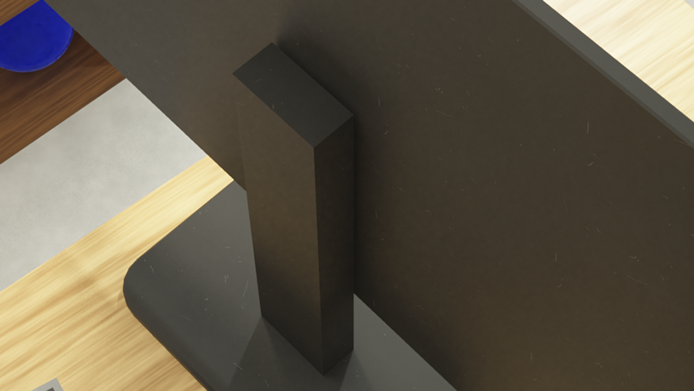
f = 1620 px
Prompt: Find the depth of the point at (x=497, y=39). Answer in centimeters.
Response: 59 centimeters

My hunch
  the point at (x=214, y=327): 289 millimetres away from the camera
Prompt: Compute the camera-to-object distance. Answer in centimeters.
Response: 98.1 centimeters

